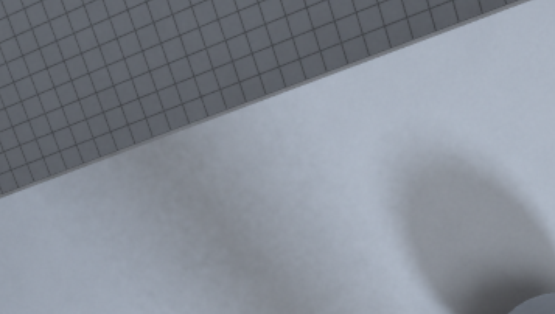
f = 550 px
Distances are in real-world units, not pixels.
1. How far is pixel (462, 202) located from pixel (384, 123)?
0.05 m.
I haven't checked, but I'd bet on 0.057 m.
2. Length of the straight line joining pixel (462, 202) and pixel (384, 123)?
0.05 m.
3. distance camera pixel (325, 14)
1.014 m.
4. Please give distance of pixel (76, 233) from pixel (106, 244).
0.017 m.
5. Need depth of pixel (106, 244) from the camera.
0.272 m.
